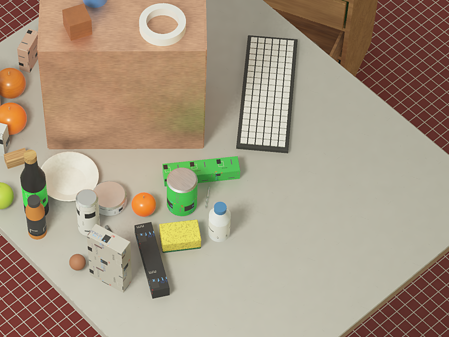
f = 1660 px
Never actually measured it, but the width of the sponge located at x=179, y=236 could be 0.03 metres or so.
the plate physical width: 0.13 metres
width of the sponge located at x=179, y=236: 0.1 metres
